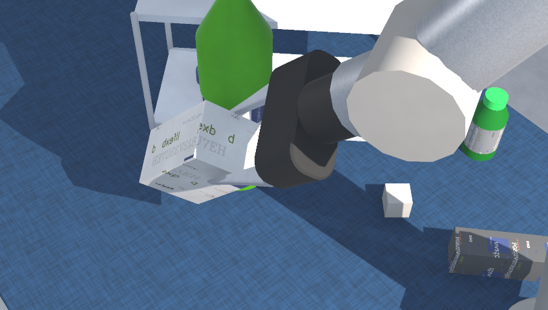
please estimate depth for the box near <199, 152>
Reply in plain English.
The distance between the lens and the box near <199, 152> is 747 millimeters.
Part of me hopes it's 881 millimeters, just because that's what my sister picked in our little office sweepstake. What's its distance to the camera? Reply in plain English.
Relative to the camera, the box near <199, 152> sits at a depth of 747 millimeters.
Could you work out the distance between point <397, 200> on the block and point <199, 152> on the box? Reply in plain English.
As the crow flies, point <397, 200> on the block to point <199, 152> on the box is 300 millimeters.
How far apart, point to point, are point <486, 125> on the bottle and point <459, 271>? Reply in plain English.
The 3D distance between point <486, 125> on the bottle and point <459, 271> comes to 202 millimeters.
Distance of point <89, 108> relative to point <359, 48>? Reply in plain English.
The Euclidean distance from point <359, 48> to point <89, 108> measures 432 millimeters.
